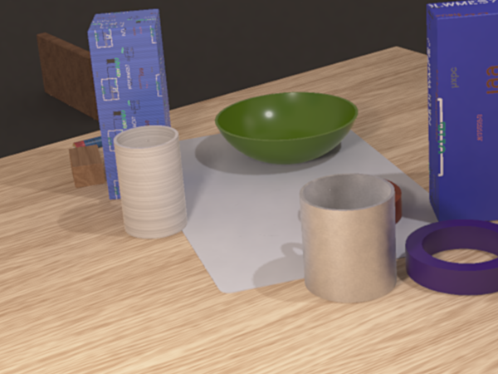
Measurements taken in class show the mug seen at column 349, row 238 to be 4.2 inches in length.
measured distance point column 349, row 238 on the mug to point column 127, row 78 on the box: 12 inches
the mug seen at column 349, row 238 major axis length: 4.2 inches
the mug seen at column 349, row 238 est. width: 2.8 inches
